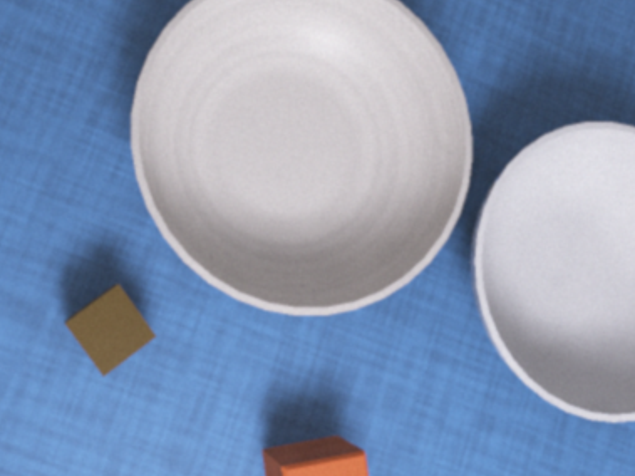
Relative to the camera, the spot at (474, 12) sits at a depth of 0.4 meters.
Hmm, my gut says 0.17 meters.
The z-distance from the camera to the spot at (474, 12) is 0.4 meters.
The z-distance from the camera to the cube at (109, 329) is 0.309 meters.
